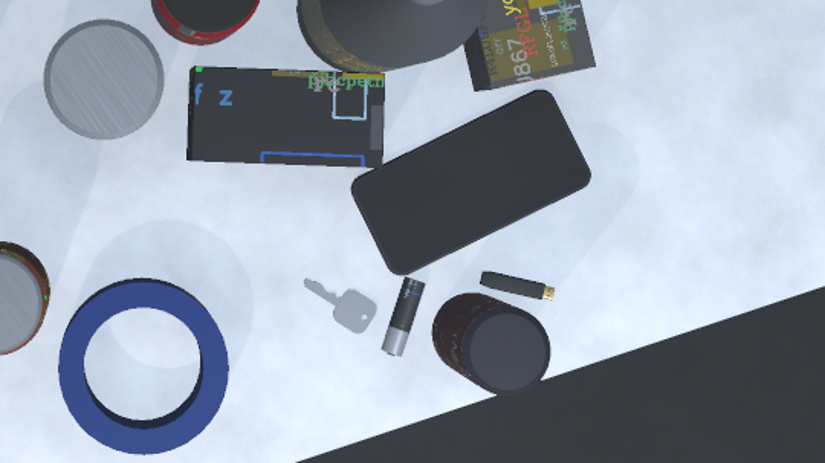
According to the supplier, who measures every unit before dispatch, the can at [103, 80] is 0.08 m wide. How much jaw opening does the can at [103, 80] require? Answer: According to the information above, 0.08 m.
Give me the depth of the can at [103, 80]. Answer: 1.57 m.
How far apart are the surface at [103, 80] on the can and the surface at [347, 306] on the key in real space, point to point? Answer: I get 0.27 m.
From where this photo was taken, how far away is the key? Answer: 1.68 m.
